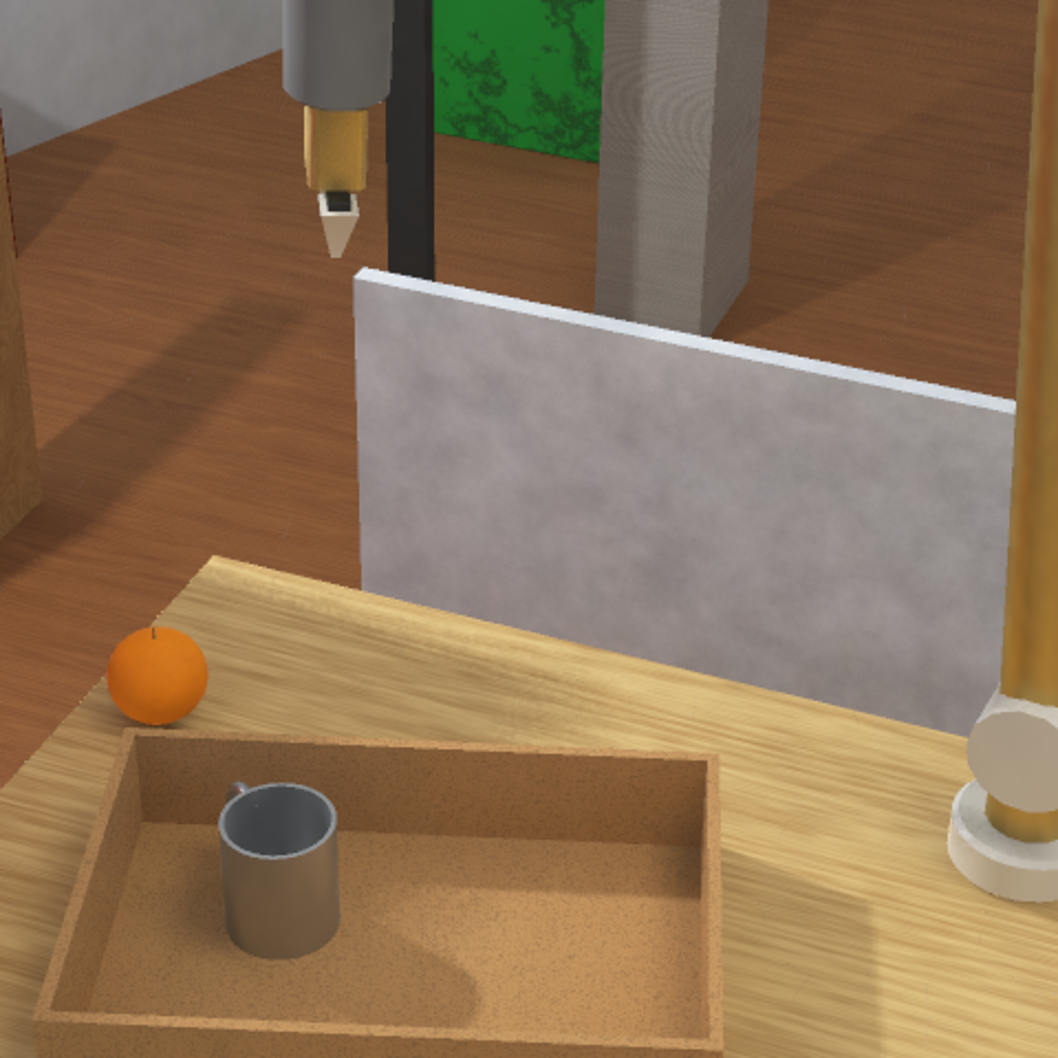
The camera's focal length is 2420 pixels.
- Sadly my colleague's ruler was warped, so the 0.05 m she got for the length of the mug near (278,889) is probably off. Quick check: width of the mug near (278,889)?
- 0.07 m.
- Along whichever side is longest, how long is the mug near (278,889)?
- 0.11 m.
